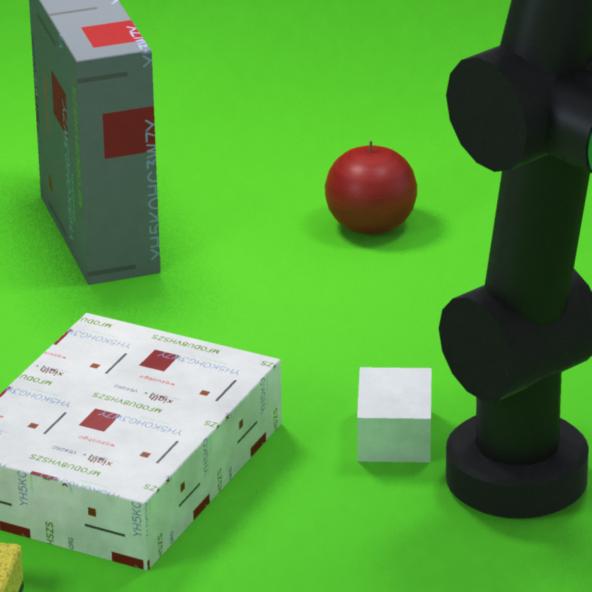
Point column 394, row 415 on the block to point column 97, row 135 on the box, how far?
0.38 metres
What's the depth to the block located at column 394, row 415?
2.41 metres
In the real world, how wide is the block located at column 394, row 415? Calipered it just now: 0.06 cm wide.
Roughly 0.06 metres. The 0.06 cm figure must have the wrong number or unit.
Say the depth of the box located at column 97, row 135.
2.61 metres
